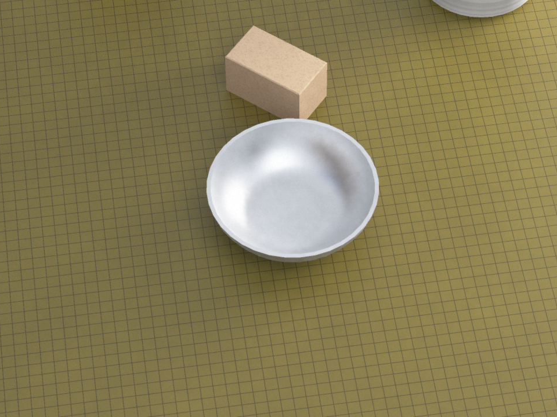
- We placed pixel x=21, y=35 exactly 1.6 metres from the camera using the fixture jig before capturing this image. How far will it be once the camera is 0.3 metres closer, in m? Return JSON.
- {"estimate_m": 1.3}
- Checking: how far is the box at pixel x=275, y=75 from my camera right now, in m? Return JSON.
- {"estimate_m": 1.52}
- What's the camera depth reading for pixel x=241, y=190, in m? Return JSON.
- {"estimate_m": 1.5}
